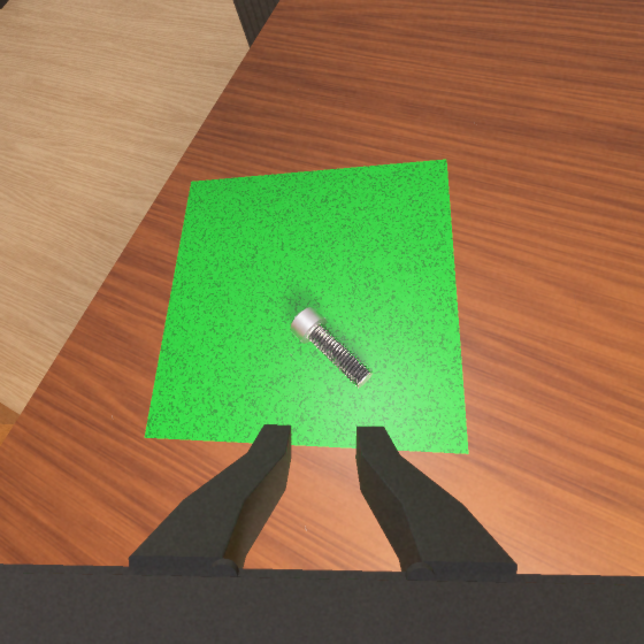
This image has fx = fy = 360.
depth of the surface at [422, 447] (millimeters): 303
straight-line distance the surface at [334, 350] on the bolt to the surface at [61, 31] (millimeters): 2376
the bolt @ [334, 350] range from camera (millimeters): 317
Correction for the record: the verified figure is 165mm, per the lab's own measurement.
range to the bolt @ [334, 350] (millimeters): 165
